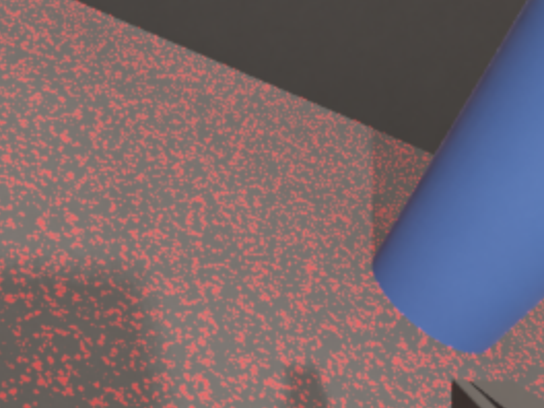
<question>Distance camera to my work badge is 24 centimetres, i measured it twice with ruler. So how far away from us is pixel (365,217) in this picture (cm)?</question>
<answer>Approximately 36.1 centimetres.</answer>
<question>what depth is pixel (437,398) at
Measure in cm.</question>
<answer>Around 28.1 centimetres.</answer>
